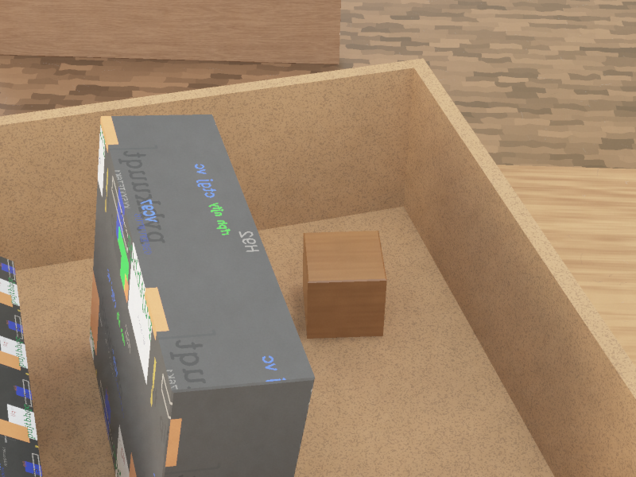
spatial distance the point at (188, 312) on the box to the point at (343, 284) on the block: 8.5 in.
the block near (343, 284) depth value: 28.4 in.
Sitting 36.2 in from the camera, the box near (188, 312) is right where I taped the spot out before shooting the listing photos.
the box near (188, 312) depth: 36.2 in.
